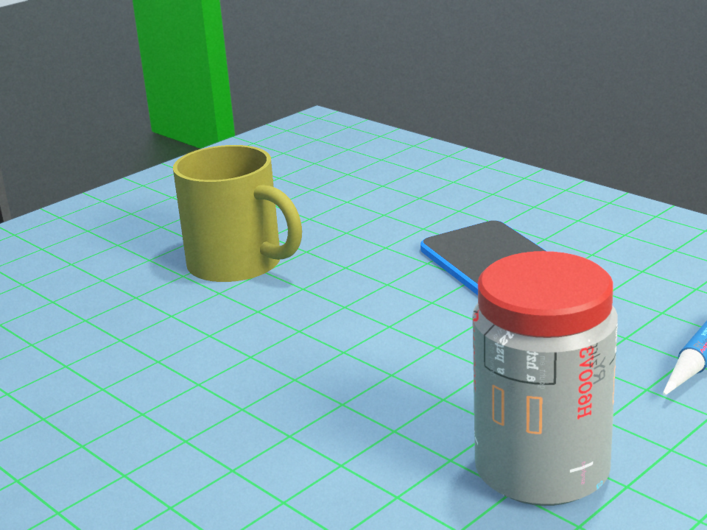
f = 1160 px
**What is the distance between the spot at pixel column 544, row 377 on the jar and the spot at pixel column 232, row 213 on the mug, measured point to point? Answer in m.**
roughly 0.32 metres

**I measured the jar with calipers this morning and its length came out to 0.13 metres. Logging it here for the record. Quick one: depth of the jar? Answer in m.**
roughly 0.56 metres

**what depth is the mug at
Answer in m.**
roughly 0.83 metres

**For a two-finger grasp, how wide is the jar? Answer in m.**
roughly 0.07 metres

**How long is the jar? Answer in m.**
0.13 metres

